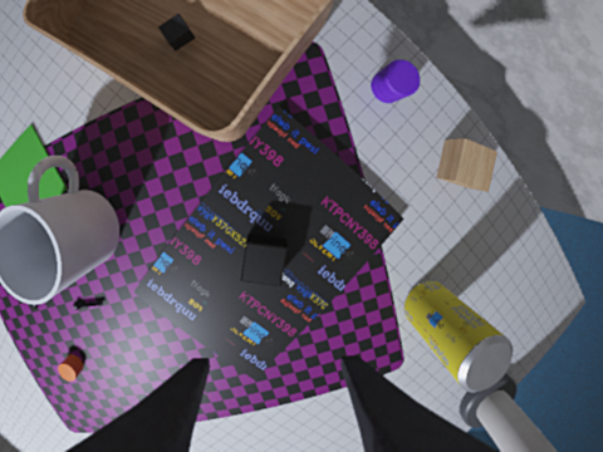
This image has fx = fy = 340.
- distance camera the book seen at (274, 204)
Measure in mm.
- ~305mm.
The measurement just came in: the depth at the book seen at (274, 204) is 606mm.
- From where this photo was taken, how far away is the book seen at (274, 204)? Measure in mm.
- 606mm.
